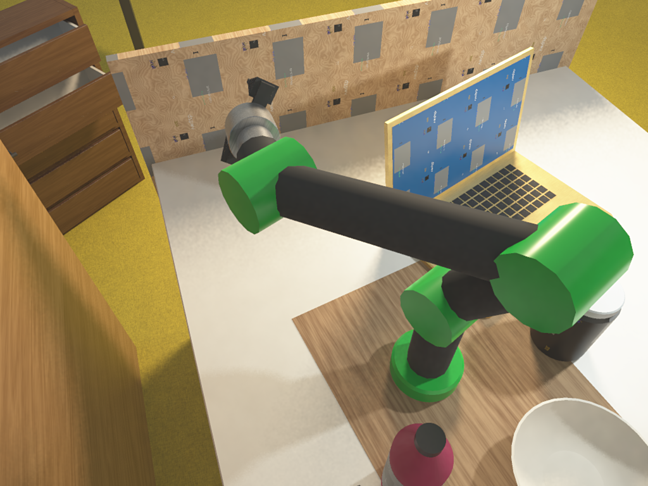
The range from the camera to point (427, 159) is 85.2 centimeters.
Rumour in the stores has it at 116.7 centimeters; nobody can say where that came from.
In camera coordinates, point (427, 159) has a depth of 85.2 centimeters.
